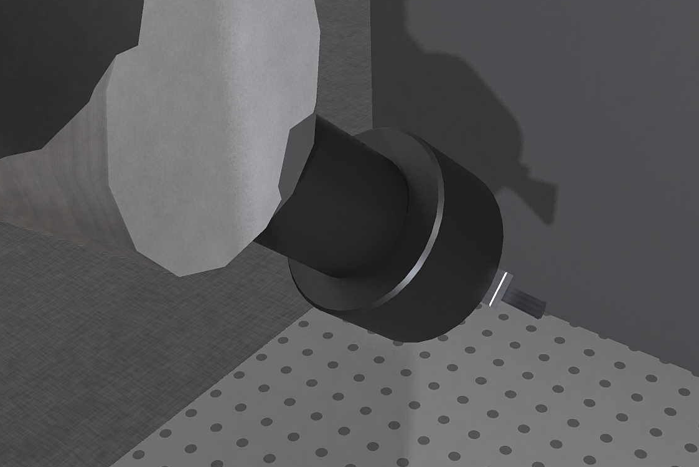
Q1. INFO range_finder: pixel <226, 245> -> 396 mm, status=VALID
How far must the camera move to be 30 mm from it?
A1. It works out to 366 mm.

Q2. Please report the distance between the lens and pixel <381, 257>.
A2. Depth: 508 mm.

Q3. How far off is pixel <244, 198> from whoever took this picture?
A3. That's 399 mm.

